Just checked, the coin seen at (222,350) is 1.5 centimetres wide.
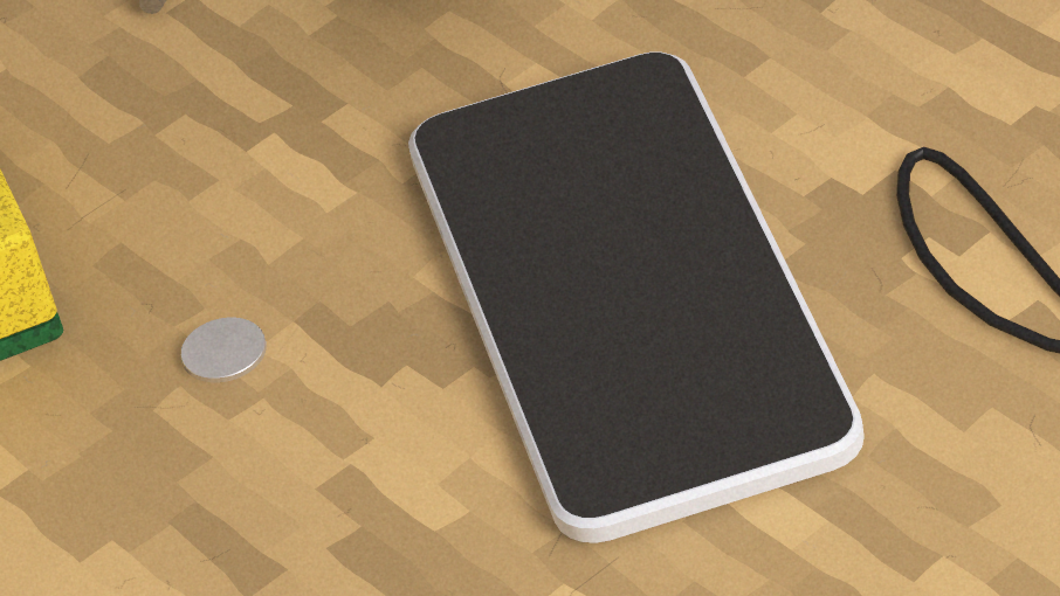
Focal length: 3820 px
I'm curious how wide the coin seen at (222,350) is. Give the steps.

Real size ≈ 1.5 cm (given)
Answer: 1.5 cm
